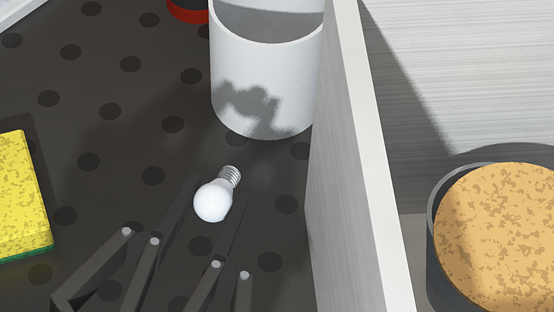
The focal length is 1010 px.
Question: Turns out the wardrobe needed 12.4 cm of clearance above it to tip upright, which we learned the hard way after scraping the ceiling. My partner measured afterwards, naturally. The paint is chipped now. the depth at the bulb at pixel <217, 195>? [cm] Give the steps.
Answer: Actual span ≈ 1.8 cm
Opposite edges: (202, 185), (232, 199)
Apparent span = sqrt((232 - 202)^2 + (199 - 185)^2) = 33 px
Distance from the camera = focal length * actual span / apparent span = 1010 * 1.8 / 33 = 55.1 cm
